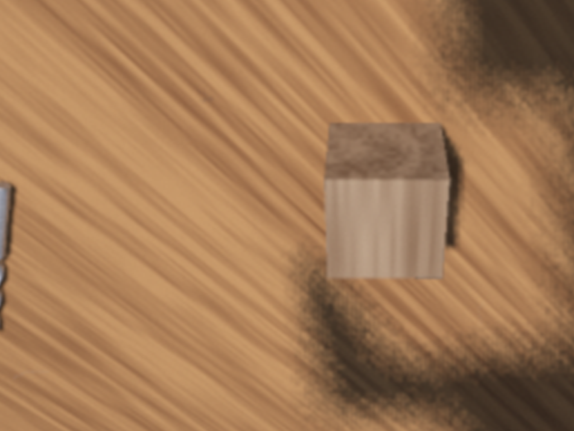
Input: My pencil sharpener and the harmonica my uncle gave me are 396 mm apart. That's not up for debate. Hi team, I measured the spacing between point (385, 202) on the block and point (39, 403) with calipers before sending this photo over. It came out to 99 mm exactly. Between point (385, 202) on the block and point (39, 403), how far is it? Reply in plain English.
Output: 99 mm
